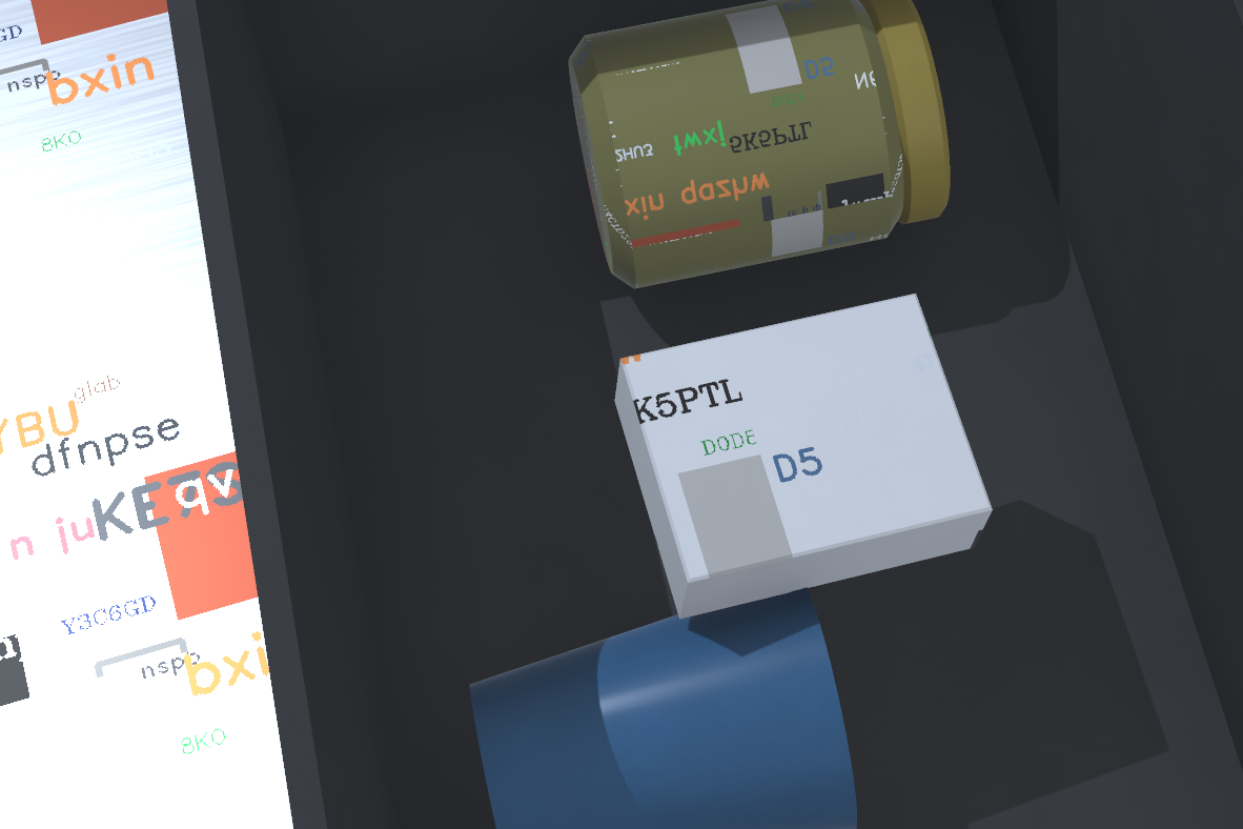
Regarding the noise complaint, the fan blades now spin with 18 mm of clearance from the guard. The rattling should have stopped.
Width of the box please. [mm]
approx. 91 mm
